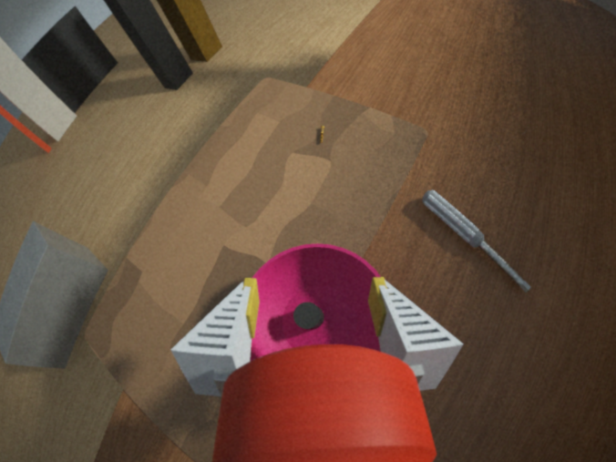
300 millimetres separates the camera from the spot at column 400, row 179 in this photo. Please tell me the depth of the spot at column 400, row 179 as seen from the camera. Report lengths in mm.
300
